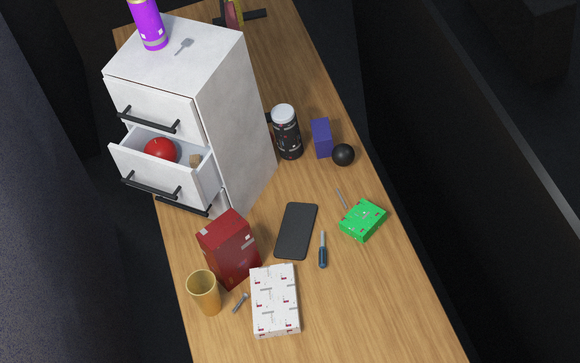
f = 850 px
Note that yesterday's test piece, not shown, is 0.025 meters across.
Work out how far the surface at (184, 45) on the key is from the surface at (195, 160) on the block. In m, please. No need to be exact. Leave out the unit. 0.3
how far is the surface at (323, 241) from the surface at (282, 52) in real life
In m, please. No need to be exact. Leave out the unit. 0.7
